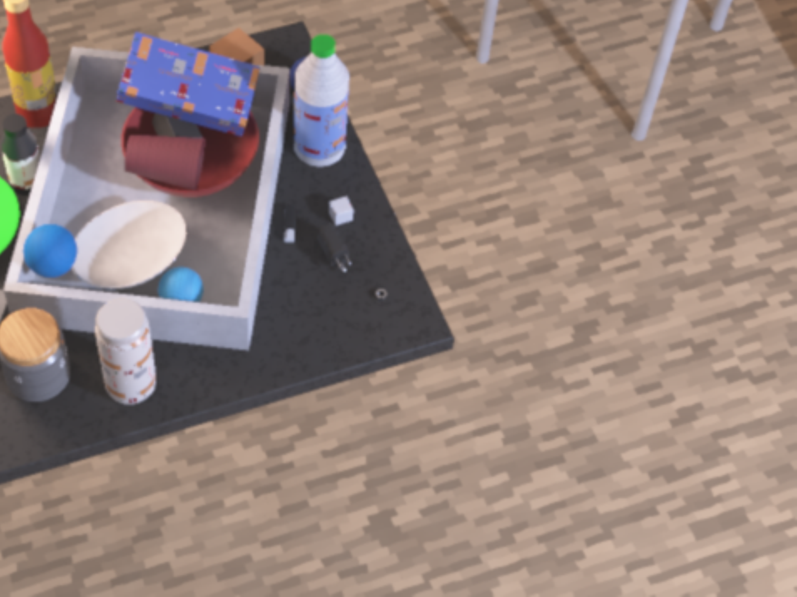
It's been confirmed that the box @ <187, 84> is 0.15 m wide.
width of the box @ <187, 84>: 0.15 m
